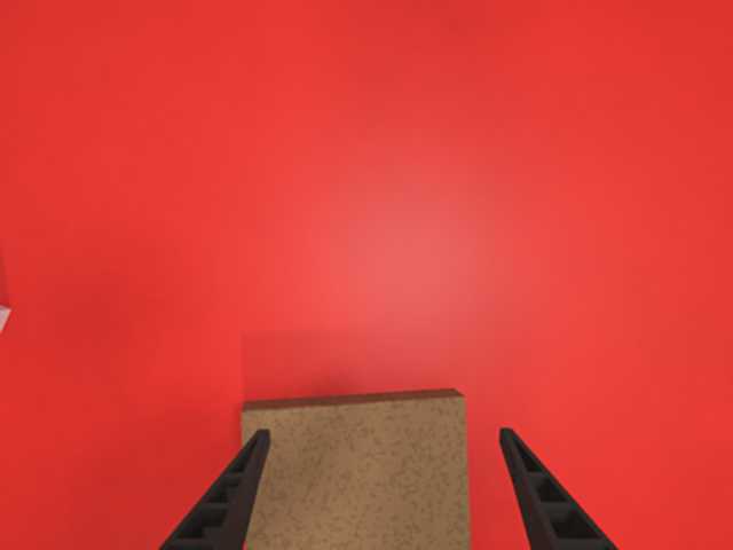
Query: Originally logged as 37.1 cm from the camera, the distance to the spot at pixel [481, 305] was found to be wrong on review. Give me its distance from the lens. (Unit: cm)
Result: Approx. 32.3 cm.
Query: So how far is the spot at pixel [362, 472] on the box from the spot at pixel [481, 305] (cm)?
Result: Approx. 12.2 cm.
